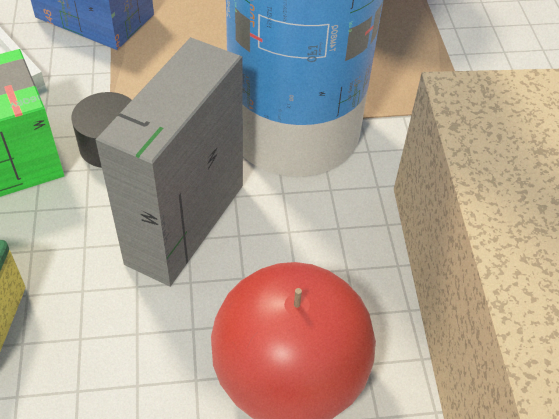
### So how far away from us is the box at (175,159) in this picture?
31.6 cm

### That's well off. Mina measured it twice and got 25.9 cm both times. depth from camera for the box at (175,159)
25.9 cm

